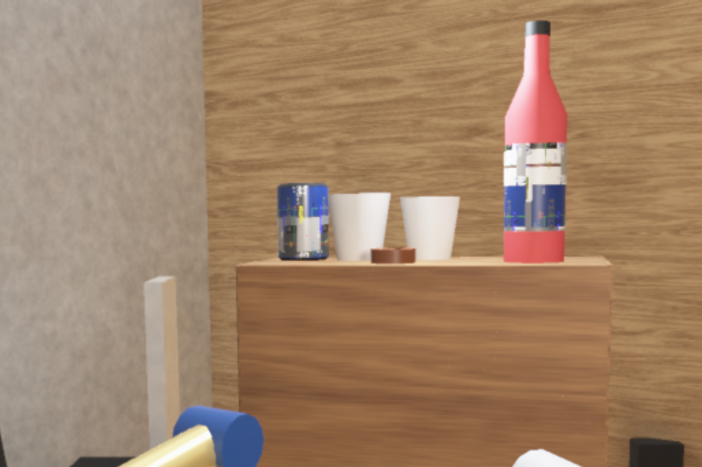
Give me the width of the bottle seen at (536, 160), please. The bottle seen at (536, 160) measures 7.3 cm across.
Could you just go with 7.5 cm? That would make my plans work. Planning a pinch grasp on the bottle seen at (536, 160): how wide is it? The true width of the bottle seen at (536, 160) is 7.3 cm.
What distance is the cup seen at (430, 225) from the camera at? The cup seen at (430, 225) is at a depth of 126.9 cm.
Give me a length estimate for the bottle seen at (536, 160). The longest visible dimension of the bottle seen at (536, 160) is 30.1 cm.
